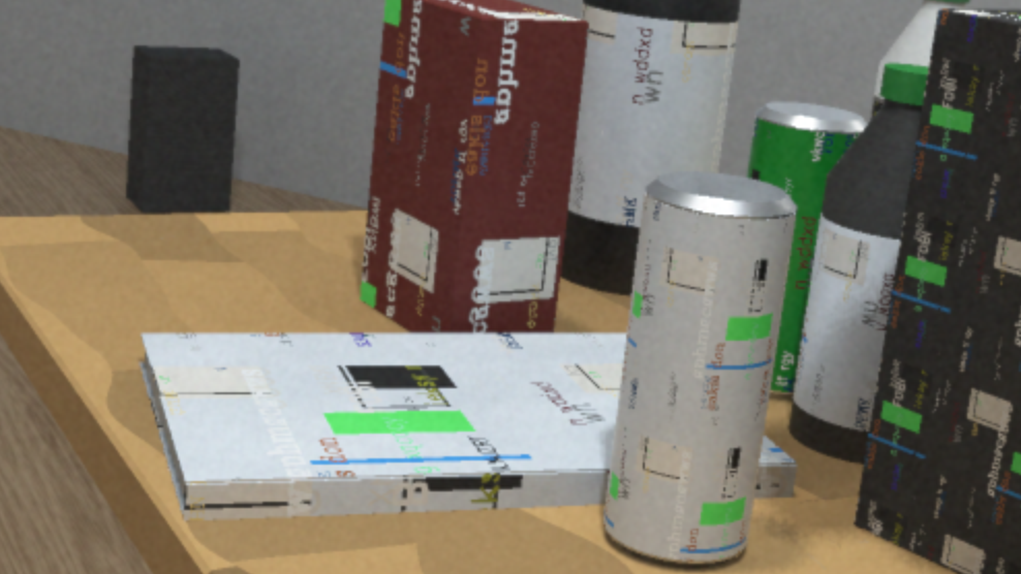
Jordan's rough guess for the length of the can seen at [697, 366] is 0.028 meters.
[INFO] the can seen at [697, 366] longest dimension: 0.139 meters
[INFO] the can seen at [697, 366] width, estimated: 0.05 meters
